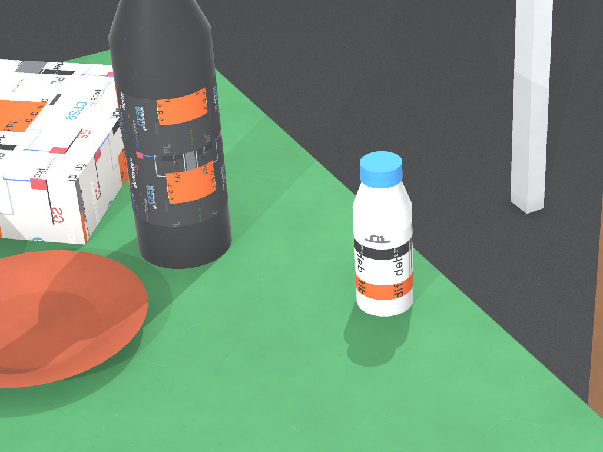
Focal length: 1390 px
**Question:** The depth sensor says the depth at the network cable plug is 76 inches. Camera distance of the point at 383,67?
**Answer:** 132.9 inches.

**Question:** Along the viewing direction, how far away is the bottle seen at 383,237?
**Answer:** 39.1 inches.

